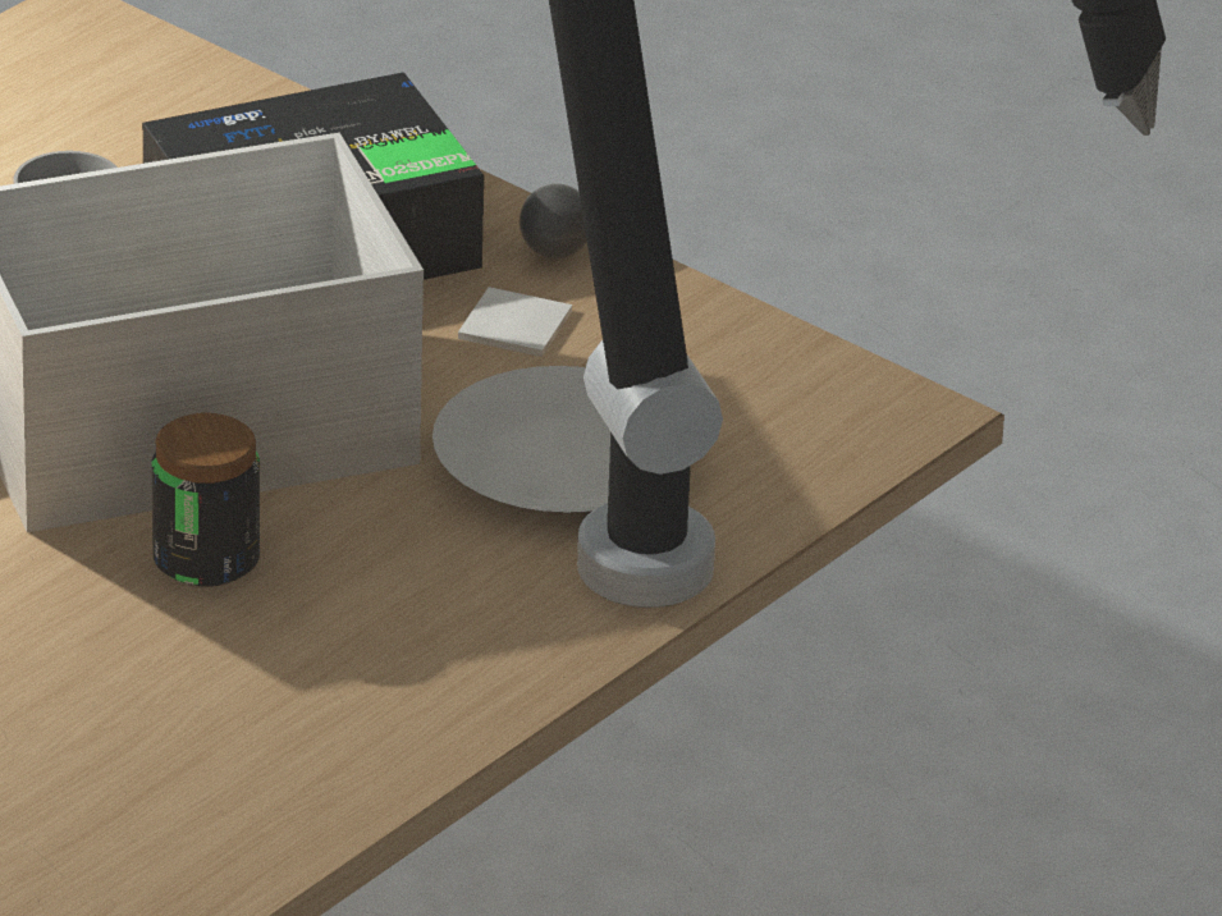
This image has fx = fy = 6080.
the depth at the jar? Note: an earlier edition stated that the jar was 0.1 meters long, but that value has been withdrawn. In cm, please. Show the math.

Physical size ≈ 12.3 cm
Endpoints: (206, 413), (206, 586)
Size in pixels = 586 - 413 = 173 px
Depth = focal length * physical size / size in pixels = 6080 * 12.3 / 173 = 432.3 cm
